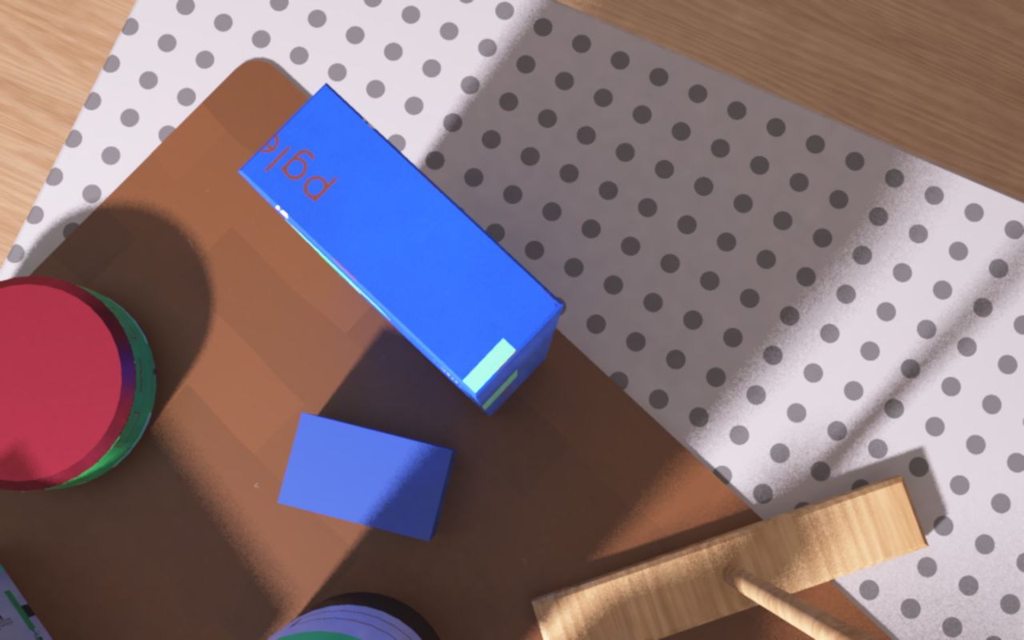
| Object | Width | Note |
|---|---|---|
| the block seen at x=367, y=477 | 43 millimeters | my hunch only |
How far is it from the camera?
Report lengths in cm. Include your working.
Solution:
Actual size ≈ 3.6 cm
Edges: (355, 521), (379, 430)
Size in pixels = √((379 − 355)² + (521 − 430)²) = 94 px
Focal length ≈ 1120 px
Depth = focal length × actual size ÷ size in pixels = 1120 × 3.6 ÷ 94 = 42.9 cm
